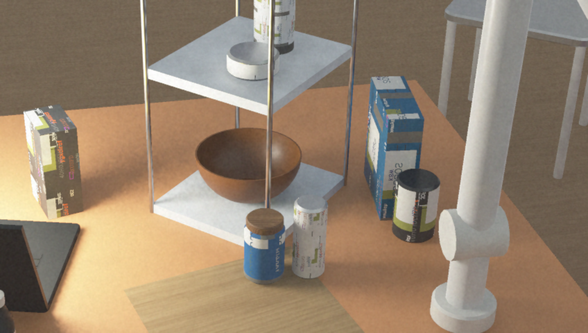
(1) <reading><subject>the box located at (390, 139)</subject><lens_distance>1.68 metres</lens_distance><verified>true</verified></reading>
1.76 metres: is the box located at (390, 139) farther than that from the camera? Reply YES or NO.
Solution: NO.
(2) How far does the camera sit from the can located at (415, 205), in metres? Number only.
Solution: 1.66
